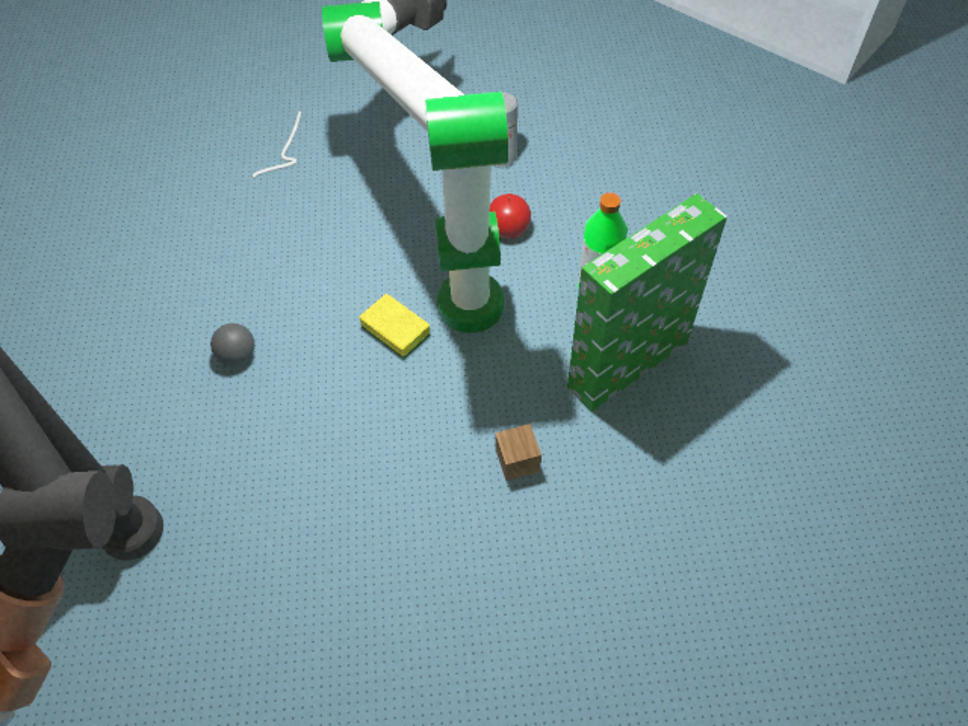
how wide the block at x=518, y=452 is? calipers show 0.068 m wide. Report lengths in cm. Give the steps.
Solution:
Actual span ≈ 6.8 cm (given)
There's nothing to calculate: the width is 6.8 cm.
